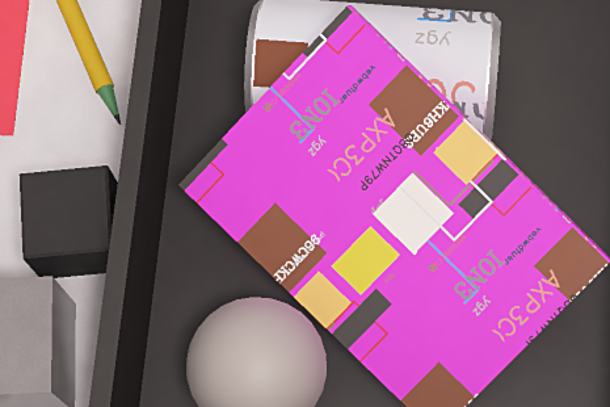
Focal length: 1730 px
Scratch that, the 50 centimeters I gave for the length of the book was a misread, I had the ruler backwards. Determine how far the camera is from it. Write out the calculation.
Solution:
Real size ≈ 17.3 cm
Endpoints: (264, 94), (523, 347)
Size in the image = sqrt((523 - 264)^2 + (347 - 94)^2) = 362 px
Distance from the camera = focal length * real size / size in the image = 1730 * 17.3 / 362 = 82.7 cm
